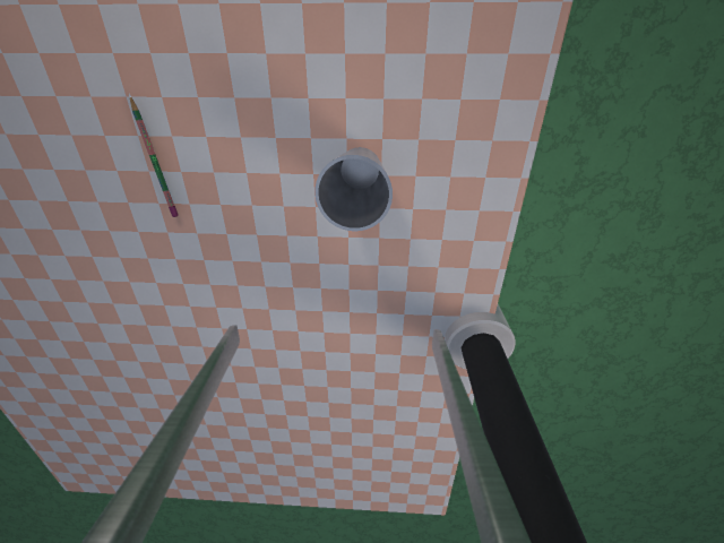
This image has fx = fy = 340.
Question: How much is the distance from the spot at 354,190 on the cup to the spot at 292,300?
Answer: 17.7cm.

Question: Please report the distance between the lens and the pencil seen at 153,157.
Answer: 36.5cm.

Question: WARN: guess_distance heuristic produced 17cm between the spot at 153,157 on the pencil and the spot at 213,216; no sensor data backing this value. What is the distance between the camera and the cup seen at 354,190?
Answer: 36.7cm.

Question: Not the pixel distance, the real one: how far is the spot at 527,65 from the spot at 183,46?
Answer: 31.9cm.

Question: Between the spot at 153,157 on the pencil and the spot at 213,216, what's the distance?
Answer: 8.3cm.

